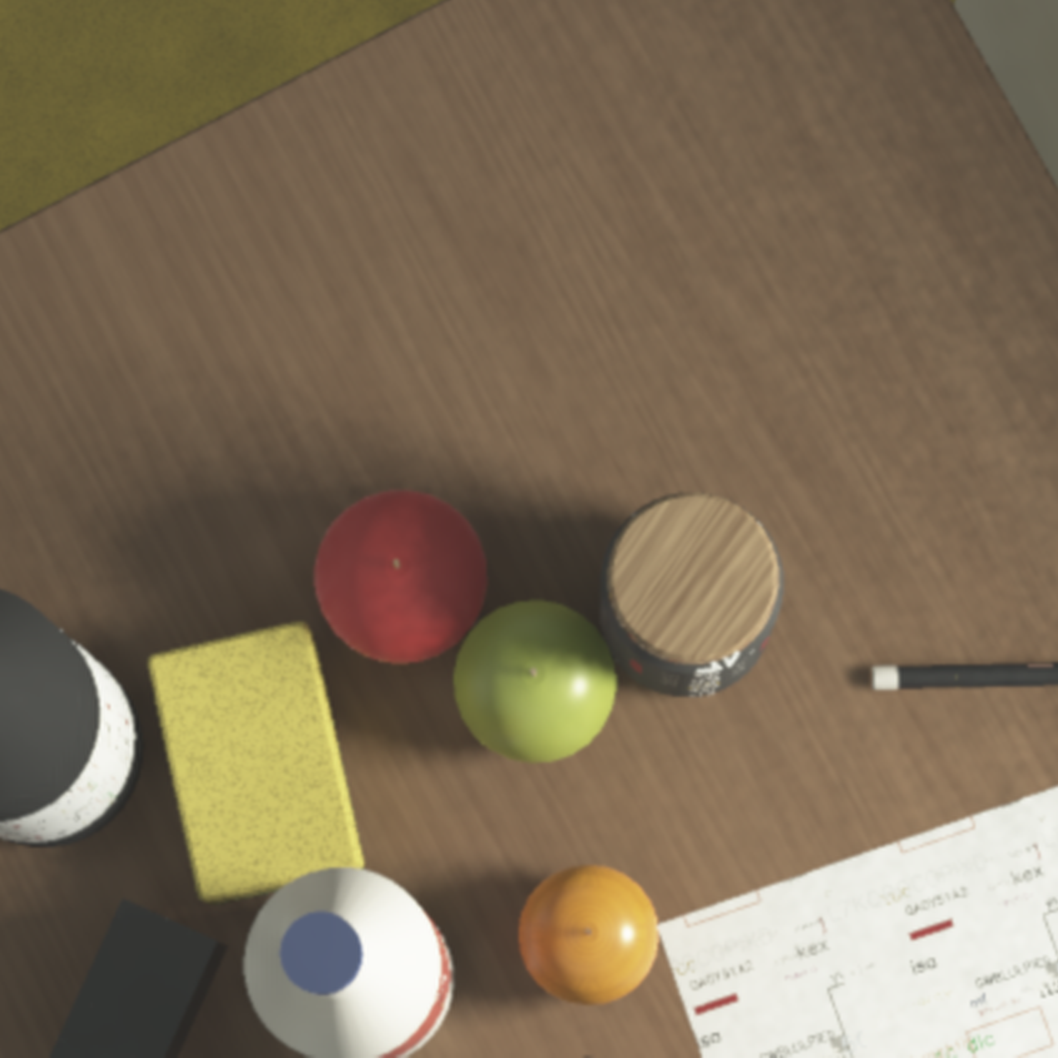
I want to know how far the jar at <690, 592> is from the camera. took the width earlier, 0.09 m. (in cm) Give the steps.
True size = 9.0 cm (your figure)
Edges: (600, 594), (780, 594)
Size in the image = 780 − 600 = 180 px
Focal length ≈ 3900 px
Distance from the camera = focal length × true size ÷ size in the image = 3900 × 9.0 ÷ 180 = 195.0 cm
